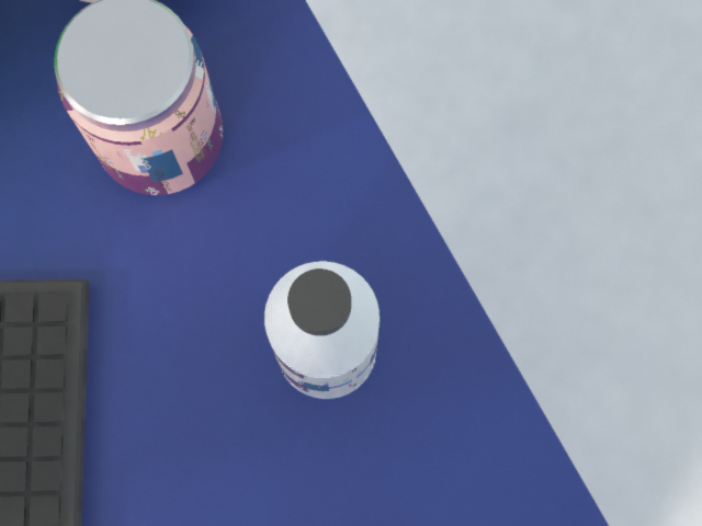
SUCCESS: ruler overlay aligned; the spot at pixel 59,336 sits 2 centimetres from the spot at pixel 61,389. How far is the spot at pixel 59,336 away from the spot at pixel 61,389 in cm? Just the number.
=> 2
